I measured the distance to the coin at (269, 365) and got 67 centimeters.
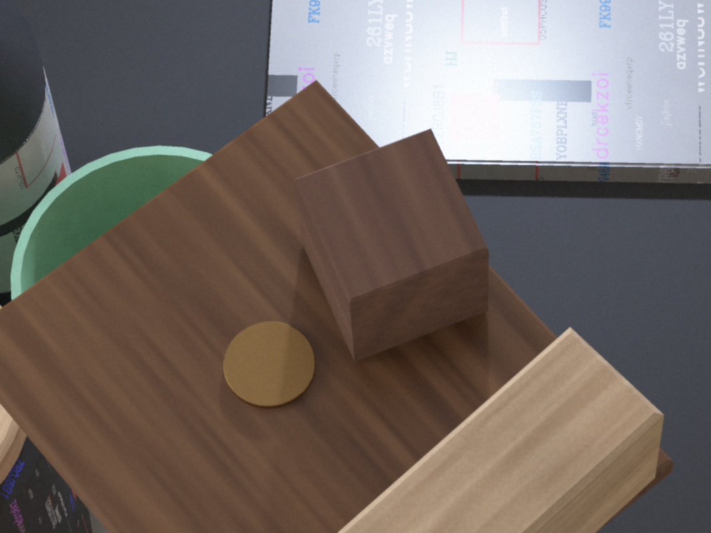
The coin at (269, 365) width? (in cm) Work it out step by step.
Distance ~ 67.0 cm (your figure)
Edges: (223, 365), (315, 365)
Apparent size = 315 - 223 = 92 px
Focal length ~ 3050 px
Actual size = distance * apparent size / focal length = 67.0 * 92 / 3050 = 2.0 cm
